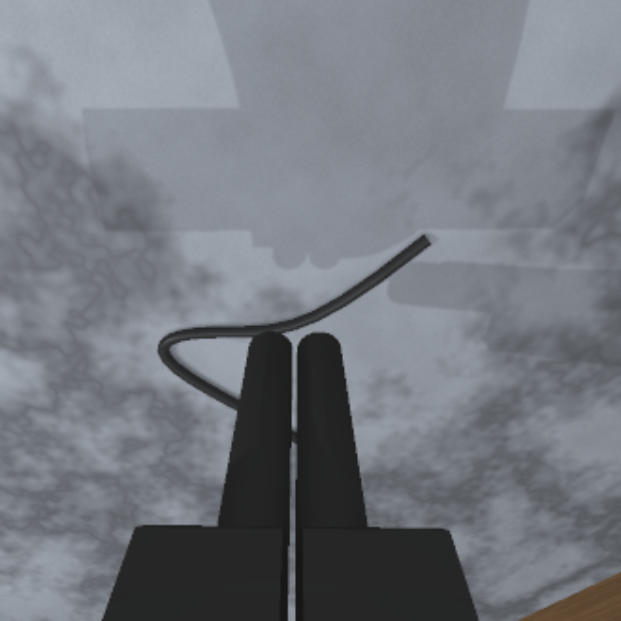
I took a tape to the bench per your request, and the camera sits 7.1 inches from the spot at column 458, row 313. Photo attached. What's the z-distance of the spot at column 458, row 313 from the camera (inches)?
7.1 inches

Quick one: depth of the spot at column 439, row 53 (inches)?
5.3 inches

